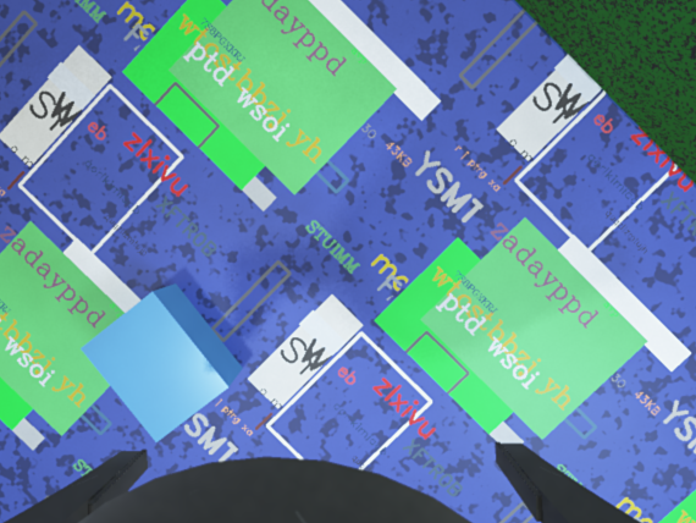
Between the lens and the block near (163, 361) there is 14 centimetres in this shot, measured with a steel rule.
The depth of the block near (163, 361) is 14 centimetres.
